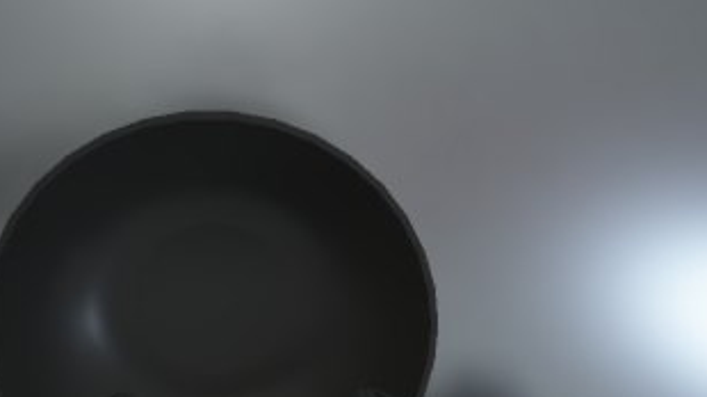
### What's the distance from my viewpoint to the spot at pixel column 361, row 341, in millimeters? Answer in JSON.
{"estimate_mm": 274}

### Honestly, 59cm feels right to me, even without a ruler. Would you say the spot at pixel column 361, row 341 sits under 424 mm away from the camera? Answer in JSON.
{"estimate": true}

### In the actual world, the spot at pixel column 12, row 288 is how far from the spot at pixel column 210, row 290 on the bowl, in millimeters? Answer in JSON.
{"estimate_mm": 91}

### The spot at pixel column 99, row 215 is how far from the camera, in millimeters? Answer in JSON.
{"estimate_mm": 239}

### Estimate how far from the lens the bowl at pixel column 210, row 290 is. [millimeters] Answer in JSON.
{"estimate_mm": 273}

